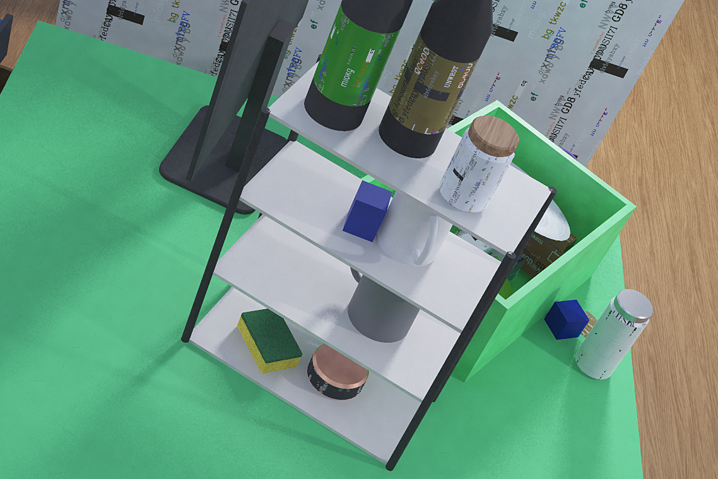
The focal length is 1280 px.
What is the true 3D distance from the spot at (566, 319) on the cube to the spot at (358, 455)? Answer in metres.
0.46
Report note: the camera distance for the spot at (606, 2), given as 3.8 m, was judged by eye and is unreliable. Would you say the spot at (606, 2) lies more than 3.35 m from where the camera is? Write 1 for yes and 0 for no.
0
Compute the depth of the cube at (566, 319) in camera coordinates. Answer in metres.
2.04
